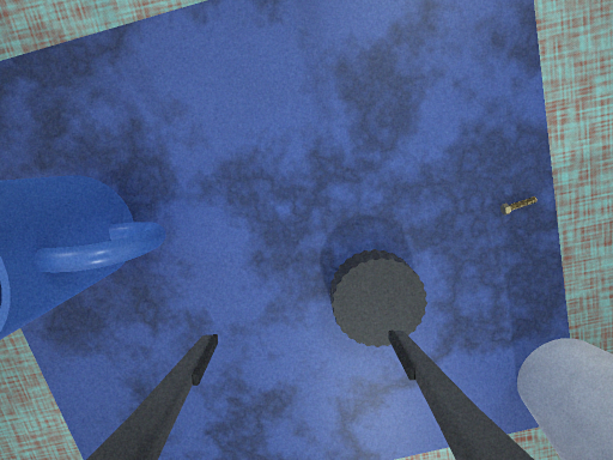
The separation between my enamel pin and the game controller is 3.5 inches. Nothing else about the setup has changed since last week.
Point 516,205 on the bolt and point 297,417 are 8 inches apart.
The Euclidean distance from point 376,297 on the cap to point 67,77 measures 8.6 inches.
